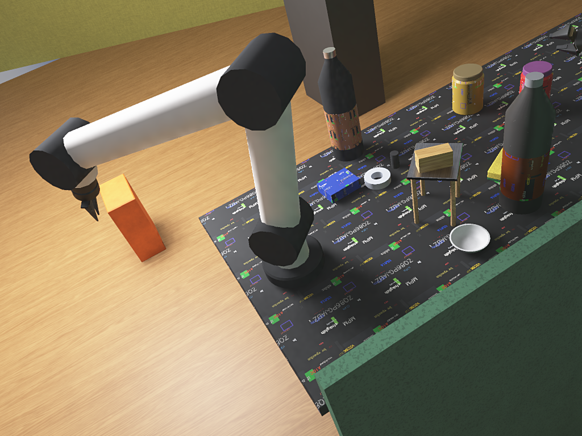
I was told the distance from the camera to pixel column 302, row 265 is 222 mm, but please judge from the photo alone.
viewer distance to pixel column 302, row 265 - 1032 mm
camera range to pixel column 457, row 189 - 1101 mm
